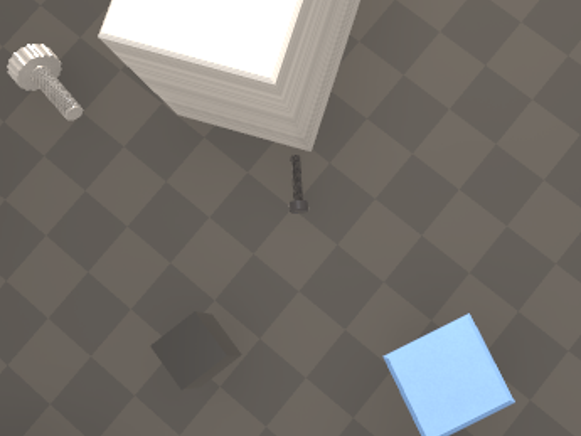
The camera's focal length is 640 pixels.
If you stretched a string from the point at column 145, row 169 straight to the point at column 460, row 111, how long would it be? 0.132 m
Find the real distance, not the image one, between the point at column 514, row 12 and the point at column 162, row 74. 0.144 m
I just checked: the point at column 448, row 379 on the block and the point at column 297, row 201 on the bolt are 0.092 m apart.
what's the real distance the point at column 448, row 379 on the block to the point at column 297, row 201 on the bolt 0.092 m
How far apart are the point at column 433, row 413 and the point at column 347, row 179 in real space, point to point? 0.101 m
